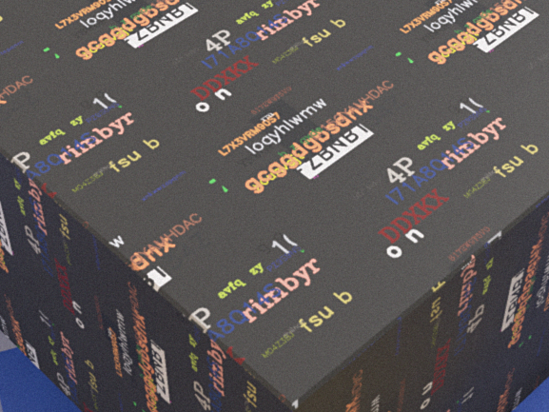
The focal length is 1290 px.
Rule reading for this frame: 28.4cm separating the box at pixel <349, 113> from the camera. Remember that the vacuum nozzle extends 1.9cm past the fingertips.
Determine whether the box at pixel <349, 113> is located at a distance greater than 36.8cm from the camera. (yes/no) No
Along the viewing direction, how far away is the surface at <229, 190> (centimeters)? The depth is 26.9cm.
